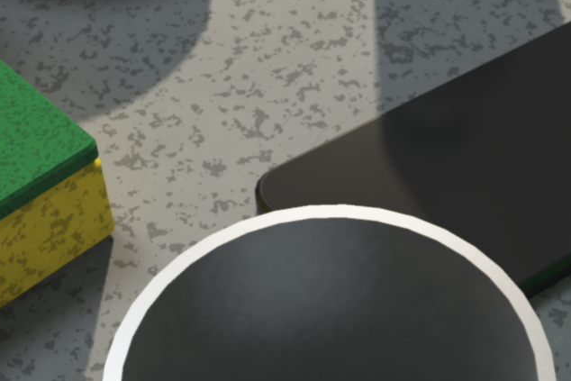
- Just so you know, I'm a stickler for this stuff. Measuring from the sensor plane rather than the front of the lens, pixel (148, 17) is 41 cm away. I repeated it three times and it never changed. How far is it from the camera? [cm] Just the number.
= 41
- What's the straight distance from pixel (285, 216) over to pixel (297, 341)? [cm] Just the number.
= 4
